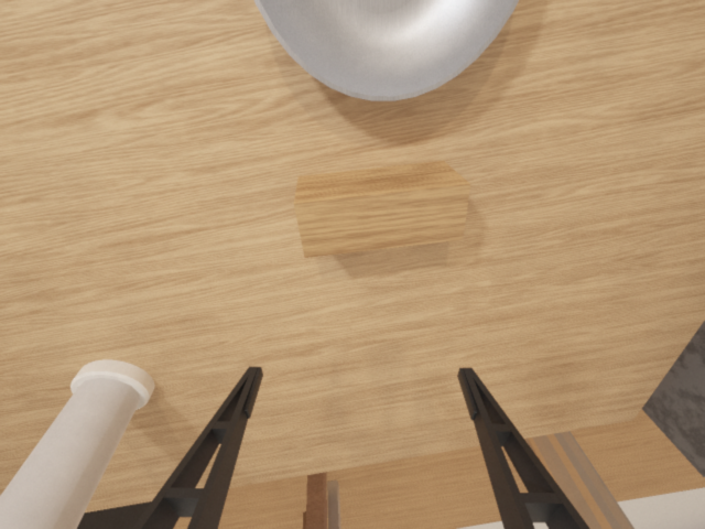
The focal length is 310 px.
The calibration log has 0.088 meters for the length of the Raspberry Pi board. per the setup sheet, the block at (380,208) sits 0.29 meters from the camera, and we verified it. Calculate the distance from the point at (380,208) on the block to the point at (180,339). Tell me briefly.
0.372 meters
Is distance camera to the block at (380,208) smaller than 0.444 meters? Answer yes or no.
Yes
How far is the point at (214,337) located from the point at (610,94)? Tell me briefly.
0.576 meters
